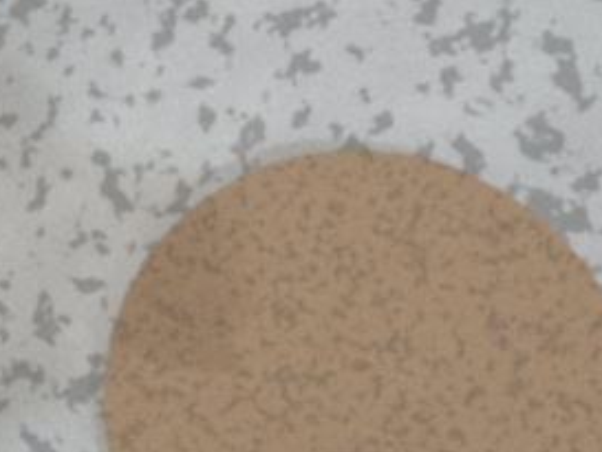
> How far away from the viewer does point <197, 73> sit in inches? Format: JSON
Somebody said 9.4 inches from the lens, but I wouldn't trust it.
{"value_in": 5.5}
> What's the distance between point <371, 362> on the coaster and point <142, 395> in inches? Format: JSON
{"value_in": 1.8}
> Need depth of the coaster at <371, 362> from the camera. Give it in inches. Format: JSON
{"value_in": 5.2}
